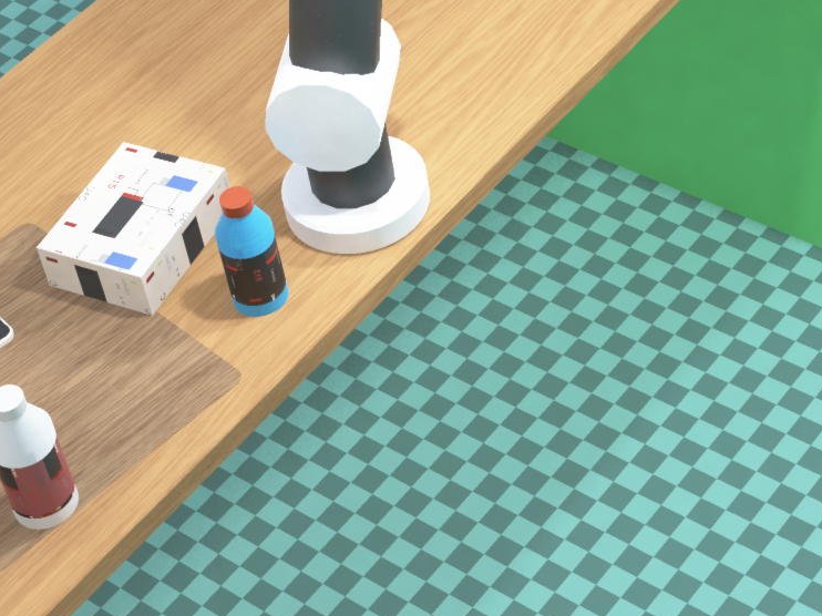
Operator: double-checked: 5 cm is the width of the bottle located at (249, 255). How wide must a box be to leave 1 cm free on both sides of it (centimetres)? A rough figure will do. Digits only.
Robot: 7
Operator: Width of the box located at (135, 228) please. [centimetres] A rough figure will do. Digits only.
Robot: 13
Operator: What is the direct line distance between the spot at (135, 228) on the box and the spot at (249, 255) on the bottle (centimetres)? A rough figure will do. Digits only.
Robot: 14
